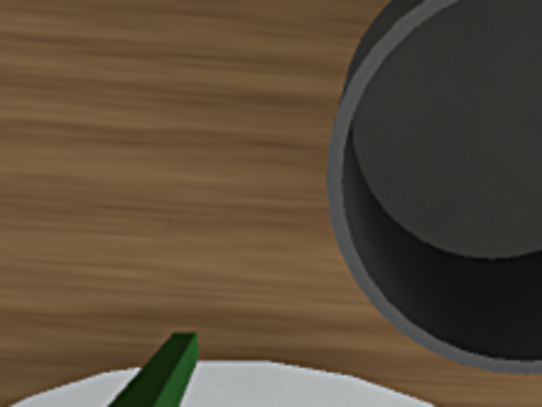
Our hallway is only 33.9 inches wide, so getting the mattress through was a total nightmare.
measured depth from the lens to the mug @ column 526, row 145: 10.7 inches
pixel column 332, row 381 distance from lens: 10.9 inches
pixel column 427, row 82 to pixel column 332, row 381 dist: 3.3 inches
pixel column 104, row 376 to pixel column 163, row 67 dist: 3.3 inches
